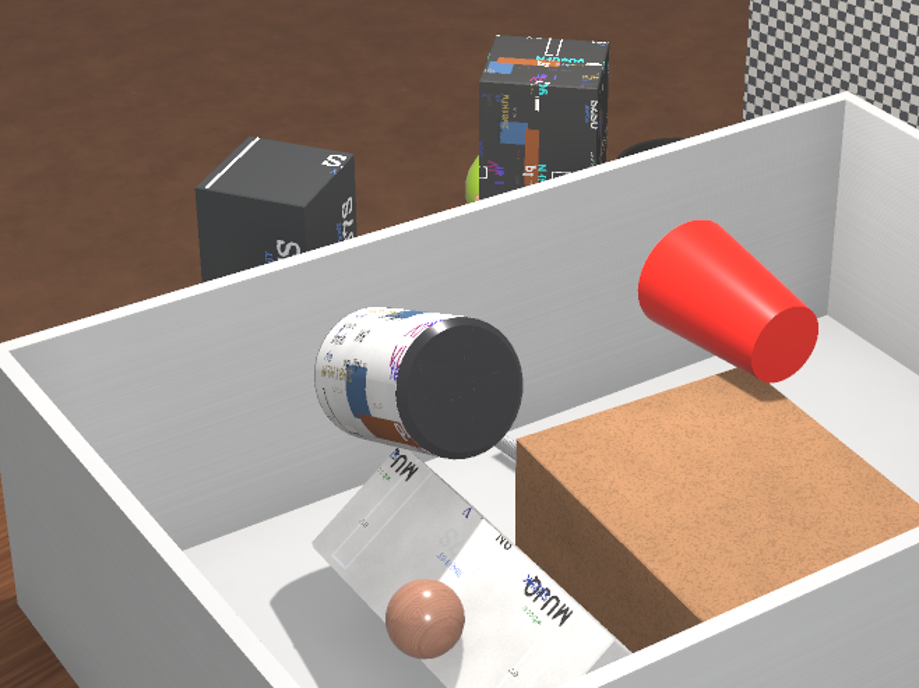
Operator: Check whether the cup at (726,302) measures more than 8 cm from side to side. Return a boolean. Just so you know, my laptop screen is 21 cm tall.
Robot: False
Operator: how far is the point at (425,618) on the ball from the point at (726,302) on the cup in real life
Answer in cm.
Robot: 29
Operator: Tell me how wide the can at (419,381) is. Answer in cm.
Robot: 7
